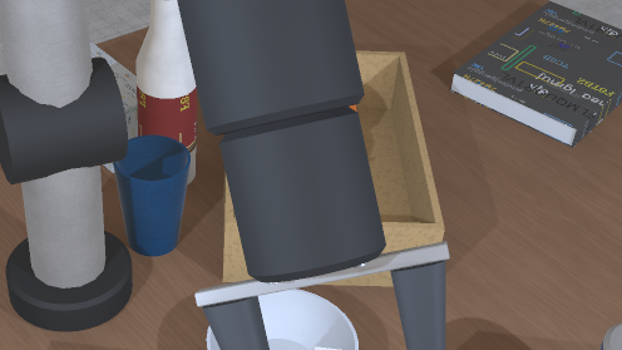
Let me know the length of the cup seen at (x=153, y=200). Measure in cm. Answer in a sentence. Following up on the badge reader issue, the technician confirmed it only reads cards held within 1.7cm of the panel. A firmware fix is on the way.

My estimate is 11.4 cm.

